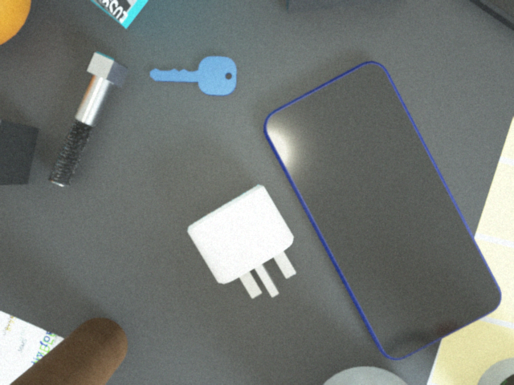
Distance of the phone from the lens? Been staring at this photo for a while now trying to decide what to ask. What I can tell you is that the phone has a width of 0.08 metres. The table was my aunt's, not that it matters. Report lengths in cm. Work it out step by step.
True span: about 8.0 cm, as given
Edges: (321, 242), (444, 179)
Span in pixels = sqrt((444 - 321)^2 + (242 - 179)^2) = 138 px
Focal length: about 420 px
Distance = focal length * true span / span in pixels = 420 * 8.0 / 138 = 24.3 cm
